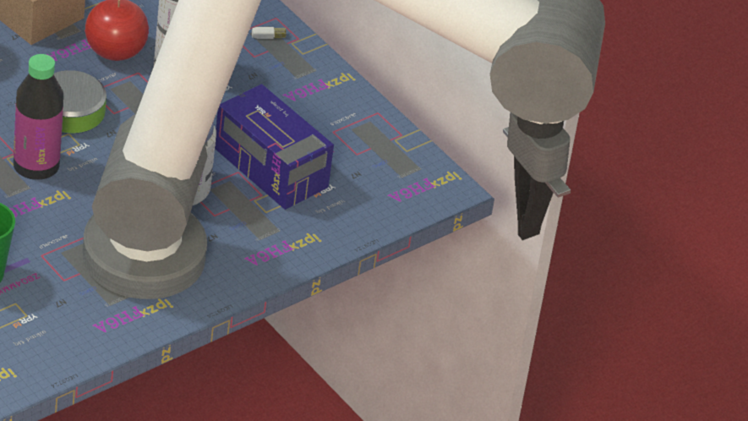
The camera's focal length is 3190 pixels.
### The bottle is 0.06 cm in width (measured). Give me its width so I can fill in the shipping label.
Roughly 0.06 m. The 0.06 cm figure must have the wrong number or unit.

